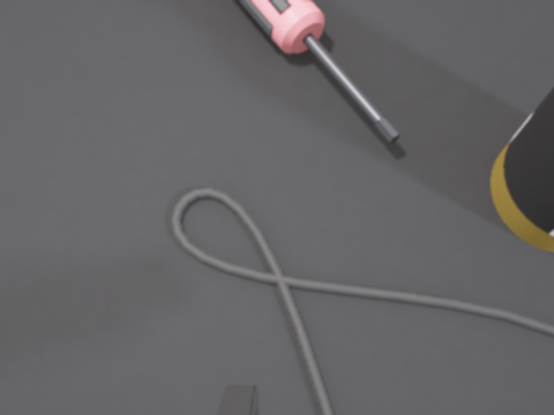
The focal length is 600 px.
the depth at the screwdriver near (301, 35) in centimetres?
25.3 centimetres
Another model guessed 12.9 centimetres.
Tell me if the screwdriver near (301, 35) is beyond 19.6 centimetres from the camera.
Yes
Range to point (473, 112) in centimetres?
26.1 centimetres
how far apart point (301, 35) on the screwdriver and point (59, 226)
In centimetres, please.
12.4 centimetres
